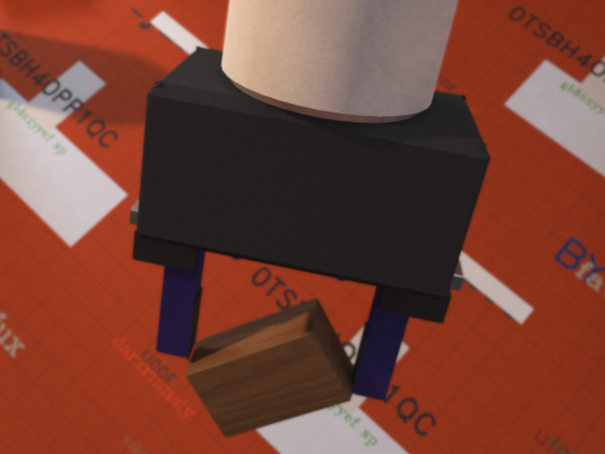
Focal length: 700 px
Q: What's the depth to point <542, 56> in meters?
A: The camera is 0.573 m from point <542, 56>.
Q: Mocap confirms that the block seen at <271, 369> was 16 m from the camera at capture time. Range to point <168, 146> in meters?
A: Estimated at 0.202 m.
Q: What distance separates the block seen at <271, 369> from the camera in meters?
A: 16 m can't be right. It looks like about 0.253 m.
